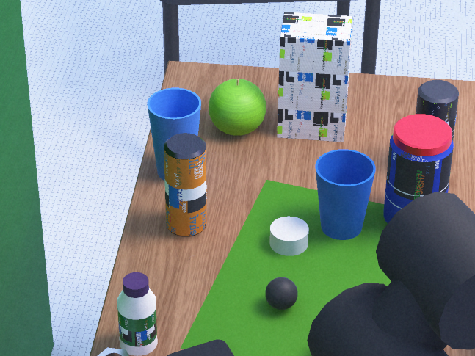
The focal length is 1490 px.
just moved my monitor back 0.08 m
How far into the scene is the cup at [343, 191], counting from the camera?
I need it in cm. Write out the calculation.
Real size: about 6.5 cm
Edge pixels: (317, 188), (367, 199)
Size in the image = sqrt((367 - 317)^2 + (199 - 188)^2) = 51 px
Distance = focal length * real size / size in the image = 1490 * 6.5 / 51 = 189.9 cm
